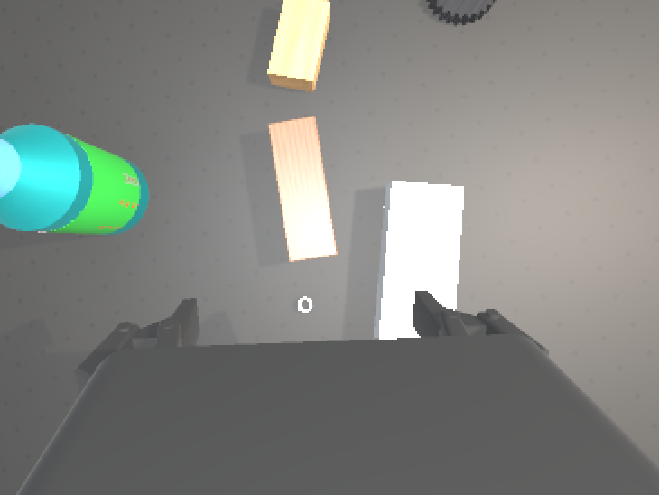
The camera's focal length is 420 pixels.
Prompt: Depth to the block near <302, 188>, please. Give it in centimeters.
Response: 27

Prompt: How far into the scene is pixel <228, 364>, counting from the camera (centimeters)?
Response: 9.7

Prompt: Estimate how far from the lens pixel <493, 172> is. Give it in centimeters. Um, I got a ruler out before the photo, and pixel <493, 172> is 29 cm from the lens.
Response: 29

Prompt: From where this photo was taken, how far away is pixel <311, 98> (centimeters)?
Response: 28.8

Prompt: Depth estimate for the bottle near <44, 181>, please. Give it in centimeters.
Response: 18.9

